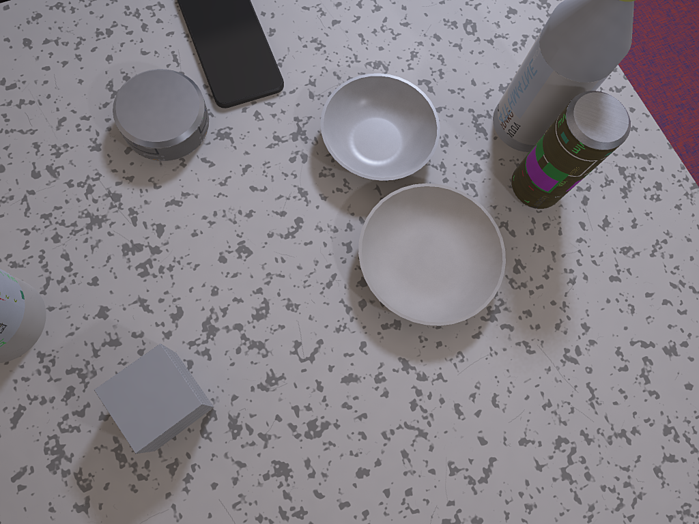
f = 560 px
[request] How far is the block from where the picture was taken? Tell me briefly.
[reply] 43.2 centimetres.
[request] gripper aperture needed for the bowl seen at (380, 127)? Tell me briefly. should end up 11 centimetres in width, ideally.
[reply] 11.6 centimetres or so.
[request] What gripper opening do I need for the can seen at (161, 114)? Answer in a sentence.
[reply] It measures about 8.3 centimetres.
